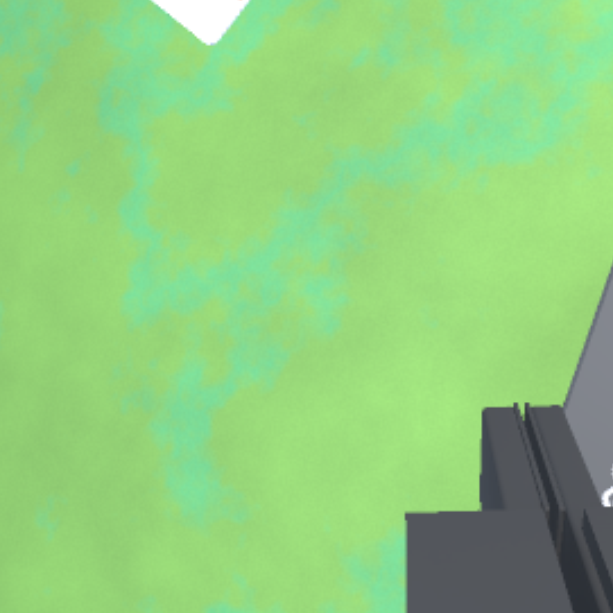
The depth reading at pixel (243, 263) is 8 in.
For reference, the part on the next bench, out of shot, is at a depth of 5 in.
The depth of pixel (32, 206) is 9 in.
